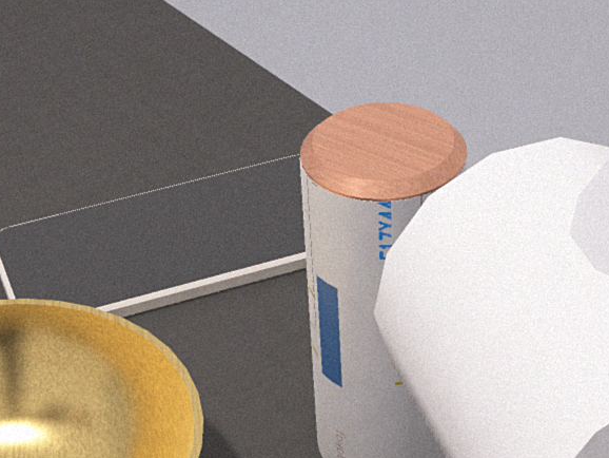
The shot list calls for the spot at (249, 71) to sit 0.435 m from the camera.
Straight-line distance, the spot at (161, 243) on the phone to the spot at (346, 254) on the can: 0.19 m.
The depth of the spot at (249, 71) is 0.803 m.
